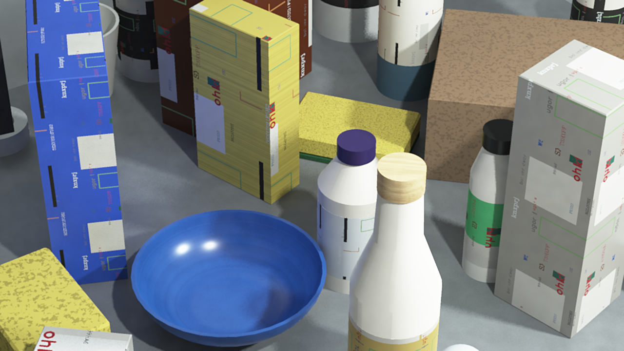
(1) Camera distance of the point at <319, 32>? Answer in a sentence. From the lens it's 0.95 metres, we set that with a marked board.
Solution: The range from the camera to the point at <319, 32> is 0.95 metres.
